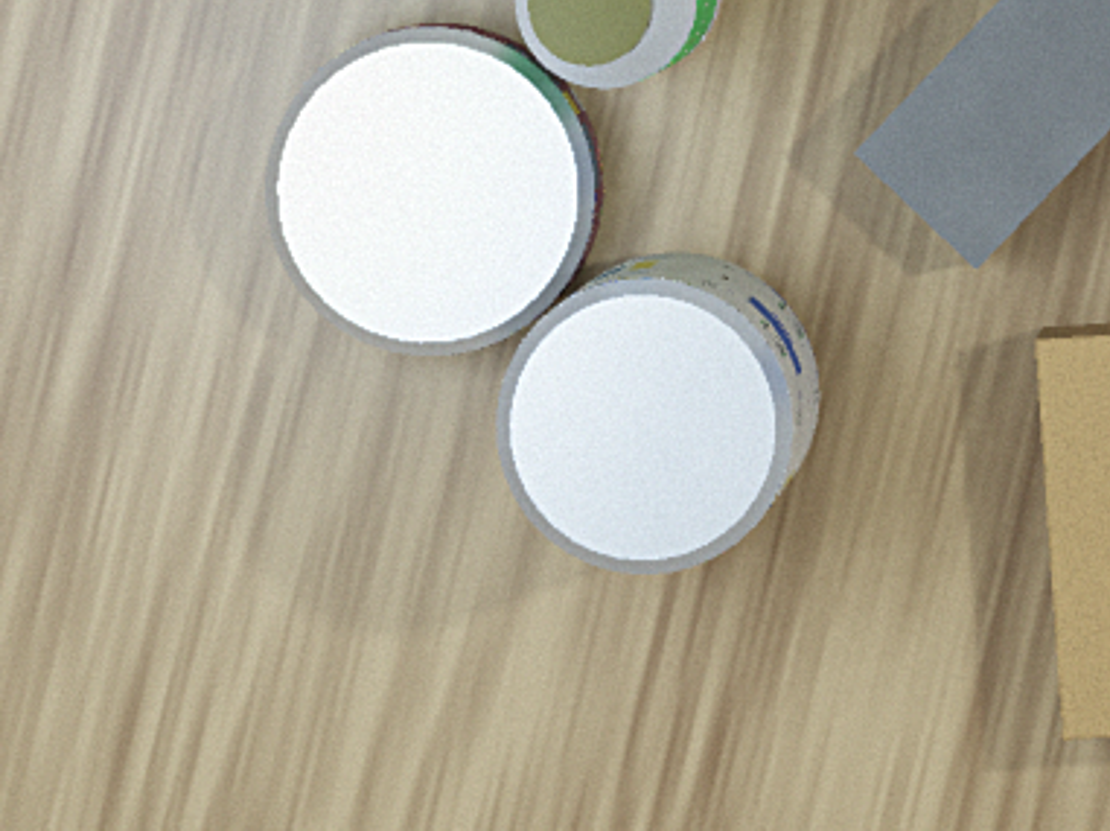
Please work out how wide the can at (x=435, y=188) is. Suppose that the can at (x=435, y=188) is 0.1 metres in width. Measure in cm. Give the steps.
True size = 10.0 cm (from the question)
There's nothing to calculate: the width is 10.0 cm.
